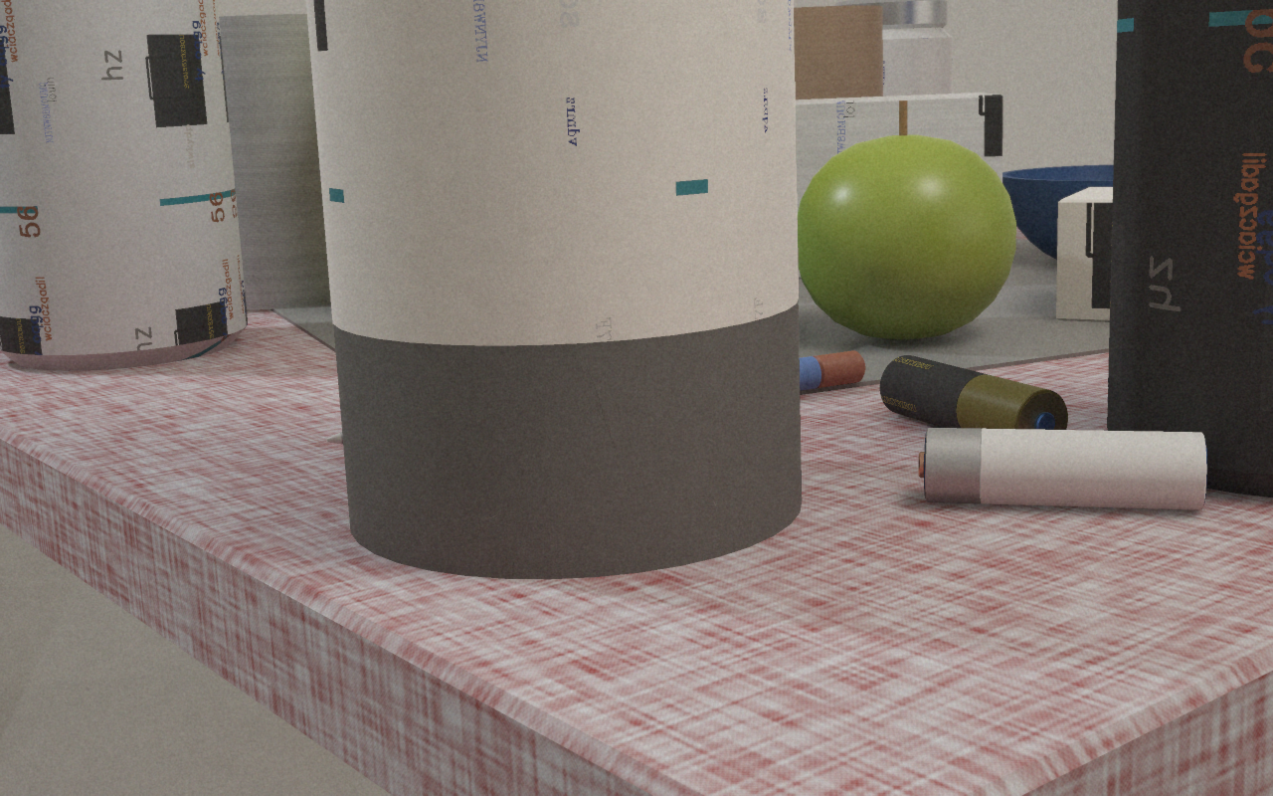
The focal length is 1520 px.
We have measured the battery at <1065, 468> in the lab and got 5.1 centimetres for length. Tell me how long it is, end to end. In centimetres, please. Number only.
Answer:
5.1
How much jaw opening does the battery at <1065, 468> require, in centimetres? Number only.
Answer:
1.4
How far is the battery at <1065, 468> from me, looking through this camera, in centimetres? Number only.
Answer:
27.9
